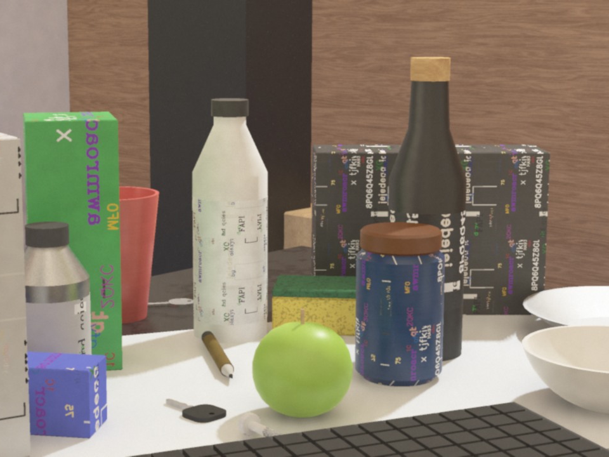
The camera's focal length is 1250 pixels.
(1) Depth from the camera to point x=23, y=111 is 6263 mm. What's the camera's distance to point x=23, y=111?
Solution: 6263 mm.
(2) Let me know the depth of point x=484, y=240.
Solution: About 1485 mm.
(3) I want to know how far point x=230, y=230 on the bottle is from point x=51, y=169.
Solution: About 222 mm.
